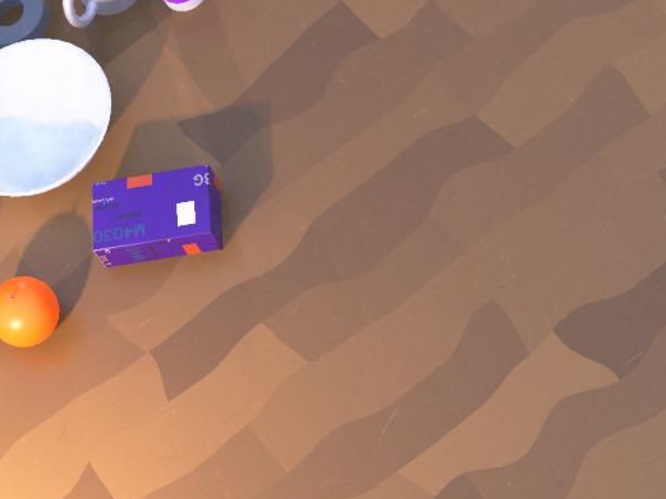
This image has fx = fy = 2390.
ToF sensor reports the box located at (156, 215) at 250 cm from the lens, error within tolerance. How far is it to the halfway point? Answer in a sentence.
That would be 125 cm.
